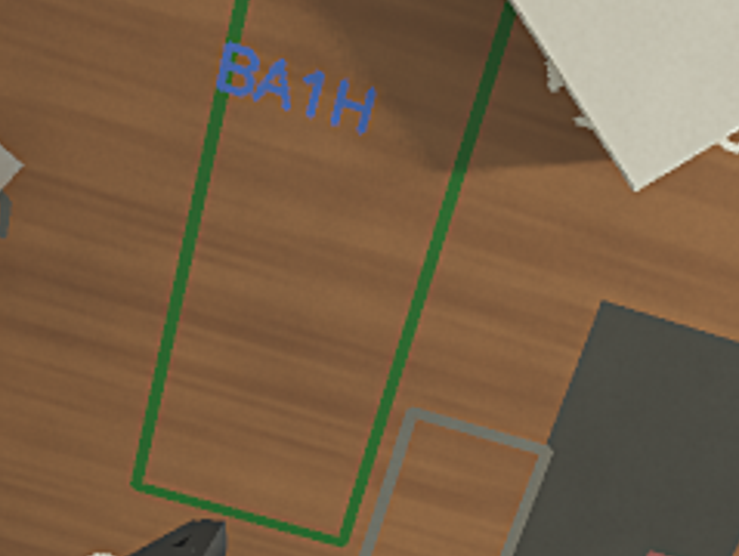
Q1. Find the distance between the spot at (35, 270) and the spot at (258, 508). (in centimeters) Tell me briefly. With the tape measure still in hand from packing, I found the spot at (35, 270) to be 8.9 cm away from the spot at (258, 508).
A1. It comes to 8.9 cm.

